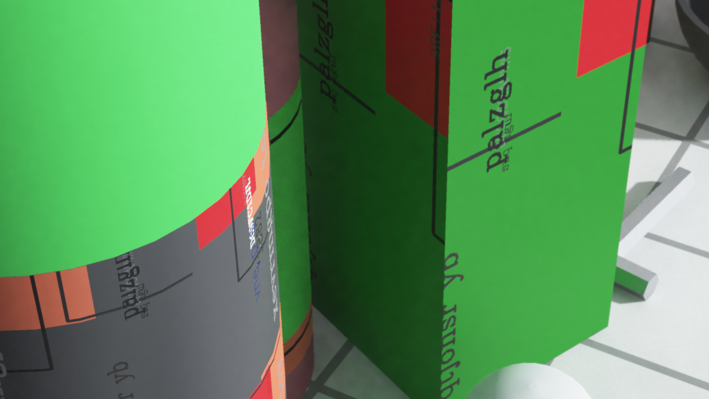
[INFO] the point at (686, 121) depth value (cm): 53.1
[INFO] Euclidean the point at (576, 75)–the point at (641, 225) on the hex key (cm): 11.9
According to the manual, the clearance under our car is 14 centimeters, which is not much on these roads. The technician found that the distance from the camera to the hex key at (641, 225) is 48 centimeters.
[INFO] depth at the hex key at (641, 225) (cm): 48
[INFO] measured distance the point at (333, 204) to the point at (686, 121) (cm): 17.6
